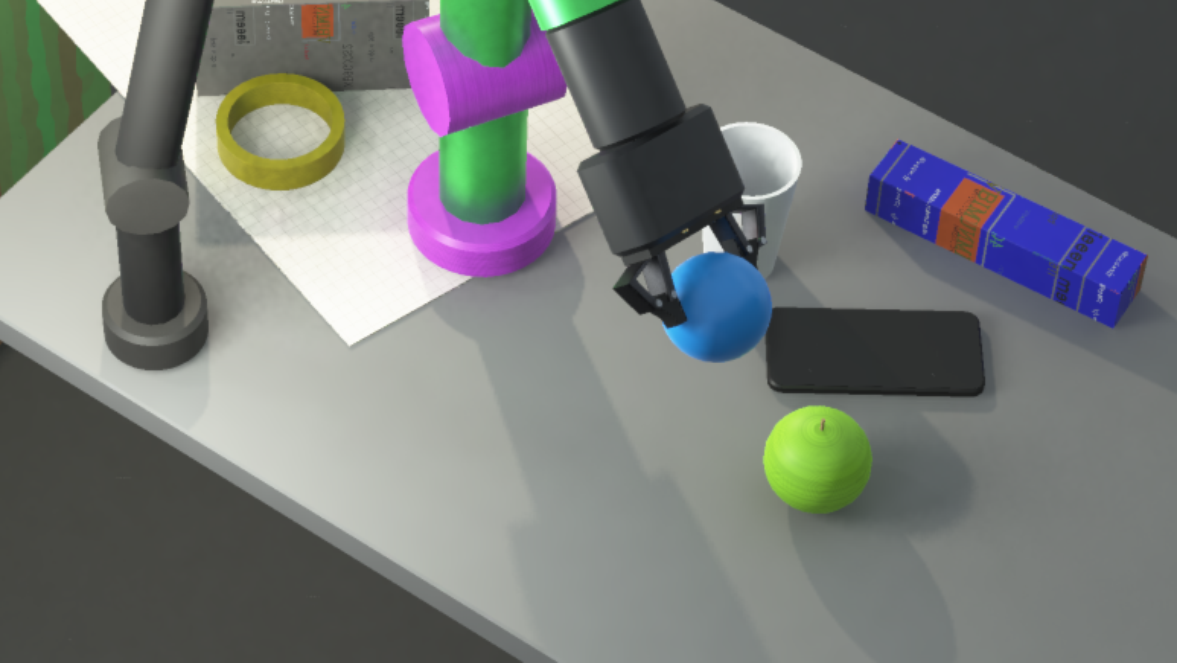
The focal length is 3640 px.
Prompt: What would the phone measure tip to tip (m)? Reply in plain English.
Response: About 0.15 m.

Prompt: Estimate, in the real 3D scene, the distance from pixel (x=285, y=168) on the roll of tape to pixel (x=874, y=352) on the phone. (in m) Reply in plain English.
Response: Looks like 0.44 m.

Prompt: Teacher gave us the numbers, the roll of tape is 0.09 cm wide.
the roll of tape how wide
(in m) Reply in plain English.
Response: I think there's been a mix-up: it looks like 0.09 m, not 0.09 cm.

